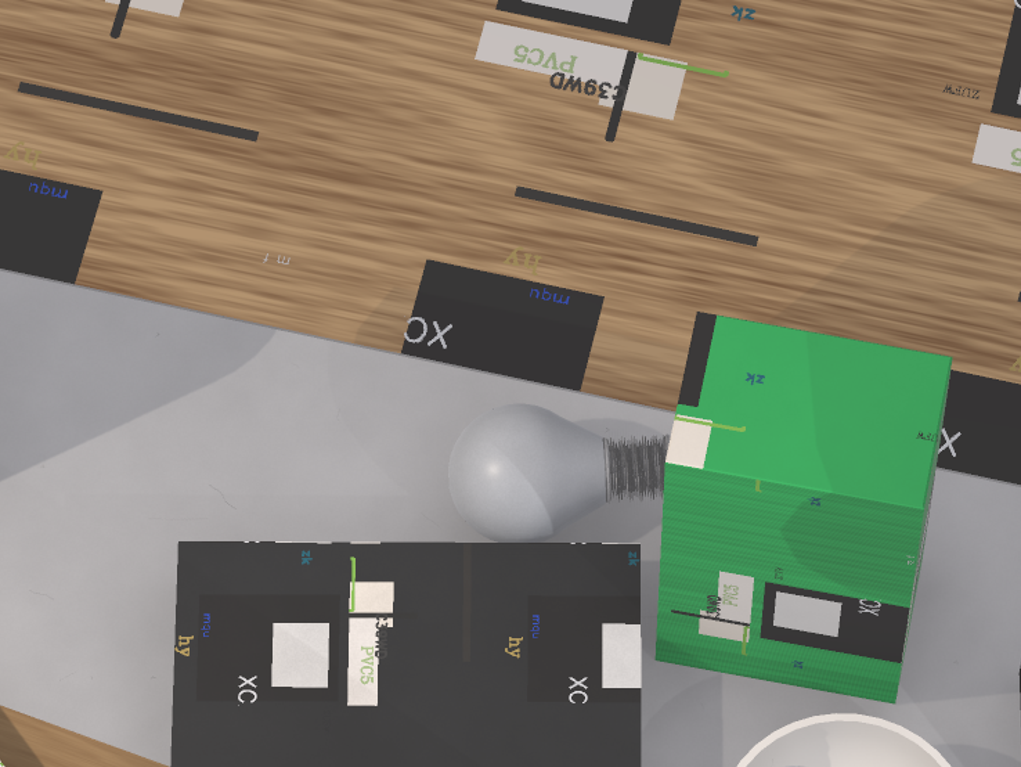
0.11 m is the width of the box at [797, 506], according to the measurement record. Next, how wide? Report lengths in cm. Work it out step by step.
Real size ≈ 11.0 cm (as stated)
Answer: 11.0 cm
